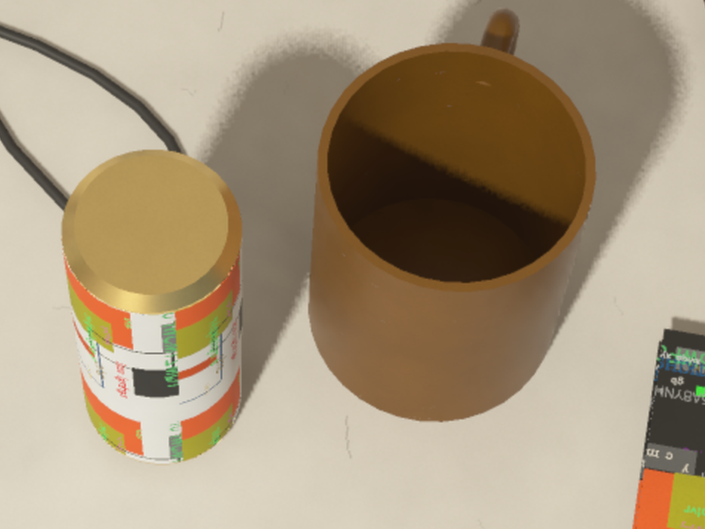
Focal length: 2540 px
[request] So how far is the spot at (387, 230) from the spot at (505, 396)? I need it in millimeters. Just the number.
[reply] 74
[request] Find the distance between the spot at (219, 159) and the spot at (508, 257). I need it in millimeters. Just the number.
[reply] 108
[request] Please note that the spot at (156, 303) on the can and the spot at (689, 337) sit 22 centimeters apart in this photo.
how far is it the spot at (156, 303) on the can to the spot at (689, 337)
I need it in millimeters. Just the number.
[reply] 220
